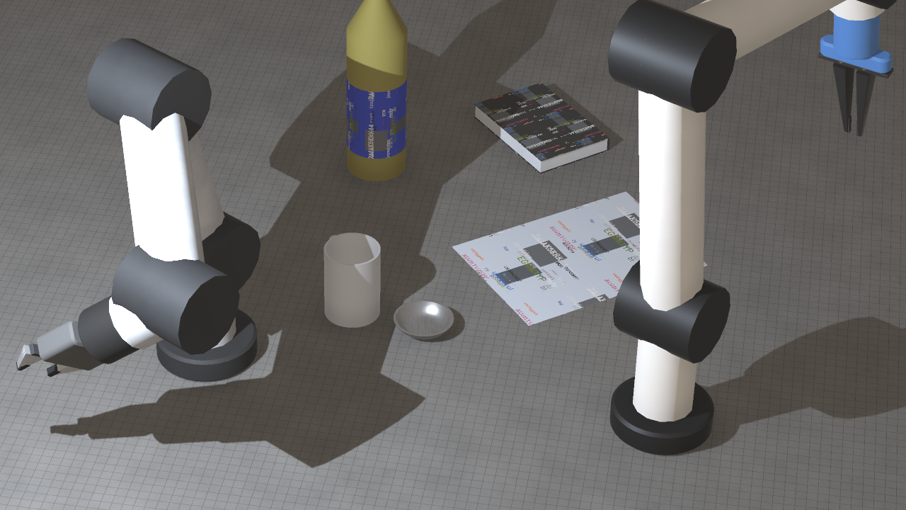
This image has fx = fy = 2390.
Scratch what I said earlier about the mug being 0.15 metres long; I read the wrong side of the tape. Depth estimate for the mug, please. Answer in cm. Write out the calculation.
Real size ≈ 12.9 cm
Edge pixels: (352, 232), (352, 327)
Apparent size = 327 - 232 = 95 px
Depth = focal length × real size / apparent size = 2390 × 12.9 / 95 = 324.5 cm
